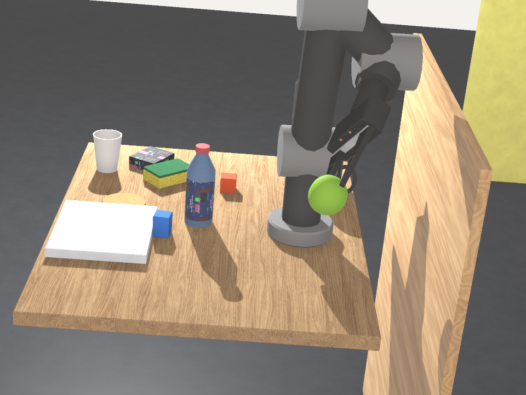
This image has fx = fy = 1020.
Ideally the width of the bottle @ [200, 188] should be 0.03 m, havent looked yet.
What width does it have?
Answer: about 0.06 m
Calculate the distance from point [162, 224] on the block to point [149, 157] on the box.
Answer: about 0.38 m
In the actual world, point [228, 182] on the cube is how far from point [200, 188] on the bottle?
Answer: about 0.21 m
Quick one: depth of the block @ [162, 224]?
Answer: about 2.12 m
